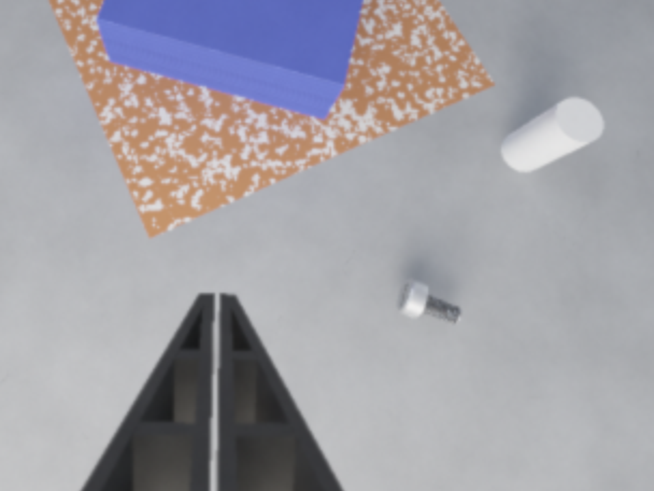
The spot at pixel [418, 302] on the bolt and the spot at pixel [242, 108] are 17.3 centimetres apart.
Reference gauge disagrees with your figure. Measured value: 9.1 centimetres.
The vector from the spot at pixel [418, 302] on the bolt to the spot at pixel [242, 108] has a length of 9.1 centimetres.
